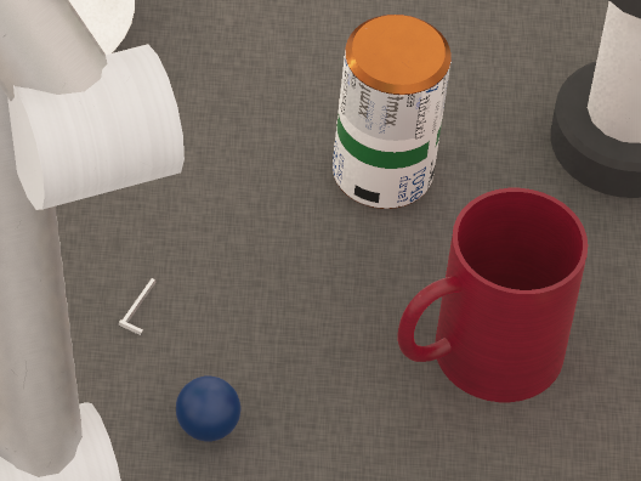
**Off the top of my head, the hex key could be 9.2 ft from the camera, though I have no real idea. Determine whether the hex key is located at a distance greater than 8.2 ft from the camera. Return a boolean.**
false

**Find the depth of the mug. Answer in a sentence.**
Along the camera's viewing axis, the mug is 6.3 ft out.

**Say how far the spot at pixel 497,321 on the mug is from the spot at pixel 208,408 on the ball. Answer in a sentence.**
As the crow flies, the spot at pixel 497,321 on the mug to the spot at pixel 208,408 on the ball is 0.6 ft.

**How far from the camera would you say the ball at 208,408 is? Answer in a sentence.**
The z-distance from the camera to the ball at 208,408 is 6.3 ft.

